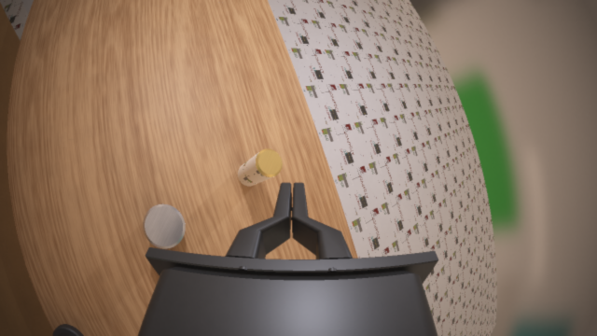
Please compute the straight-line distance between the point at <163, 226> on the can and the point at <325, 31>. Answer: 225.8 centimetres
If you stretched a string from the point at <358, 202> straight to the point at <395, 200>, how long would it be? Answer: 45.6 centimetres
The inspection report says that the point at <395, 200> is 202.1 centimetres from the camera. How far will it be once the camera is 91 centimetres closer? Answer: 111.1 centimetres
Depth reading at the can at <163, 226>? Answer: 34.2 centimetres
